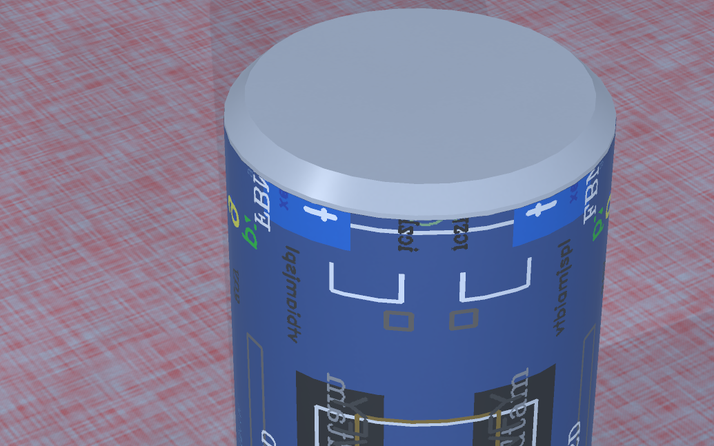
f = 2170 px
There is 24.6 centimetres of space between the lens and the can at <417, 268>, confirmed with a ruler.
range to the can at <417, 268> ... 24.6 centimetres
